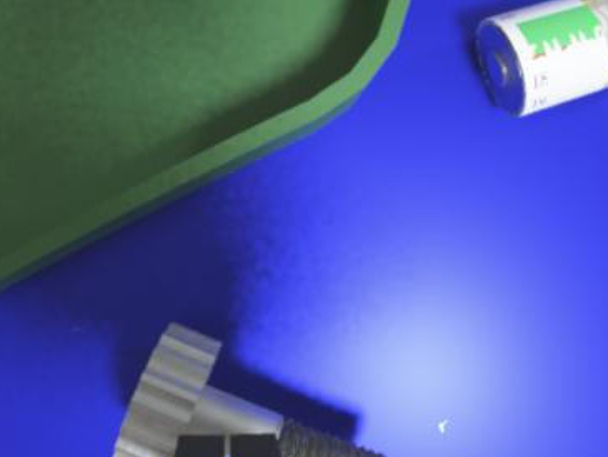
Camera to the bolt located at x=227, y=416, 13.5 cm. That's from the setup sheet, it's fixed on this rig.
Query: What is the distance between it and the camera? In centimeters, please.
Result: 13.5
